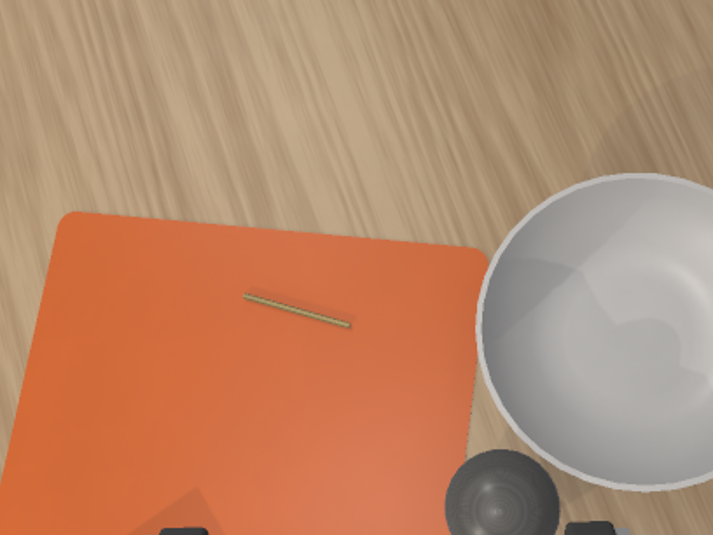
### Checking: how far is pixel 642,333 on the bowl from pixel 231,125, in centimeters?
27.5 centimetres

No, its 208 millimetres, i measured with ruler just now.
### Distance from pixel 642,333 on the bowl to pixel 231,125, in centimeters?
20.8 centimetres

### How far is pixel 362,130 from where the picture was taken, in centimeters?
33.9 centimetres

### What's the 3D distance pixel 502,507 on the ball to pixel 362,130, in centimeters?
18 centimetres

